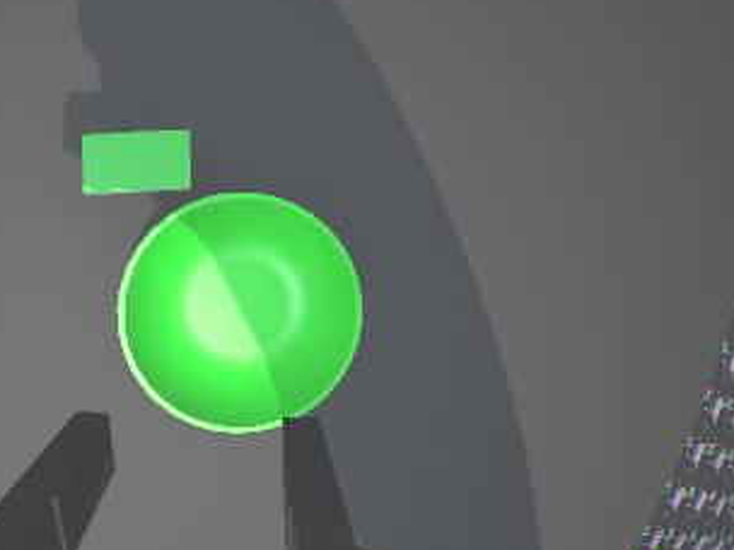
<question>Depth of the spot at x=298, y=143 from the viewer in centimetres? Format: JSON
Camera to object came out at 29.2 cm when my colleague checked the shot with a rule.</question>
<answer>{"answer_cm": 29.2}</answer>
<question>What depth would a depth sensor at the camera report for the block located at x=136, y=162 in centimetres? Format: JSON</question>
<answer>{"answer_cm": 24.3}</answer>
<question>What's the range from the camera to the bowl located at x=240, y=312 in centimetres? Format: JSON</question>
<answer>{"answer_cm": 28.9}</answer>
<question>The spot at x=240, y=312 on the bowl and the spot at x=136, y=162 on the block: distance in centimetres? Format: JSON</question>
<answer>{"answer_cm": 9.4}</answer>
